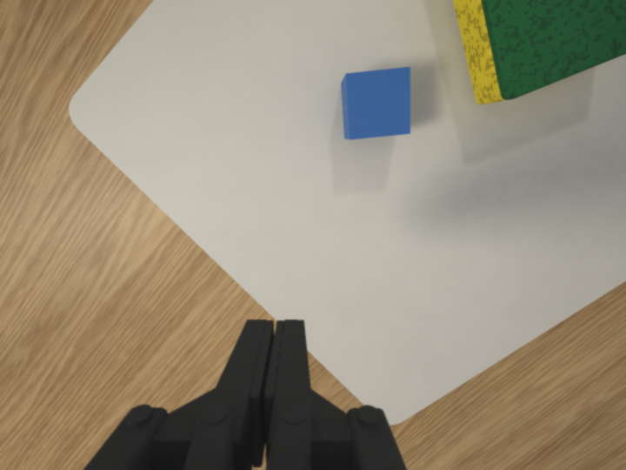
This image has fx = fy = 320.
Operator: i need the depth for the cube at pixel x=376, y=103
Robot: 15.3 centimeters
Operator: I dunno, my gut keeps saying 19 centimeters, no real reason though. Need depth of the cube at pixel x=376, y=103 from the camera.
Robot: 15.3 centimeters
